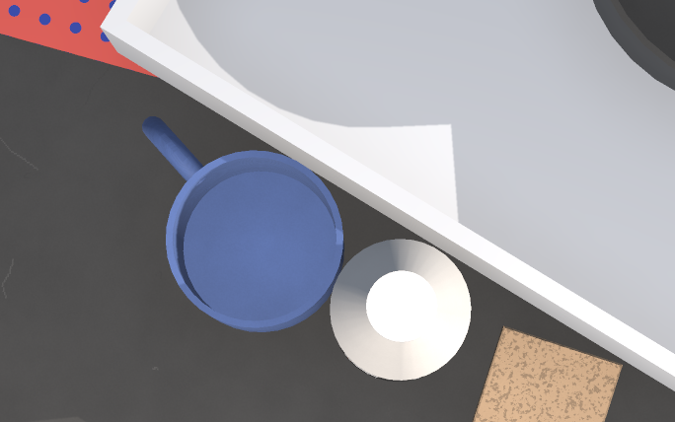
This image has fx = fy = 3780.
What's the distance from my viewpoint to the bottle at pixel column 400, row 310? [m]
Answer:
1.59 m
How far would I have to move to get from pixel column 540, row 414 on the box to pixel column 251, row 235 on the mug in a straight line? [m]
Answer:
0.16 m
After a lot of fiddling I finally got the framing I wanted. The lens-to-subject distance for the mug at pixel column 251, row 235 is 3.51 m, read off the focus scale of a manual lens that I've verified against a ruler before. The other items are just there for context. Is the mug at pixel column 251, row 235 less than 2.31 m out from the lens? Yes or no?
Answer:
no
